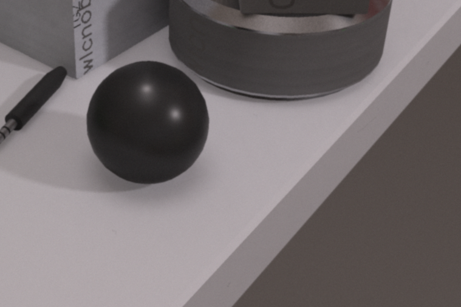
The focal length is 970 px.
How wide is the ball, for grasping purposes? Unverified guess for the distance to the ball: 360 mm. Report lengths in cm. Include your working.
Distance ≈ 30.5 cm
Endpoints: (87, 122), (208, 122)
Size in pixels = 208 − 87 = 121 px
Actual size = distance × size in pixels / focal length = 30.5 × 121 / 970 = 3.8 cm
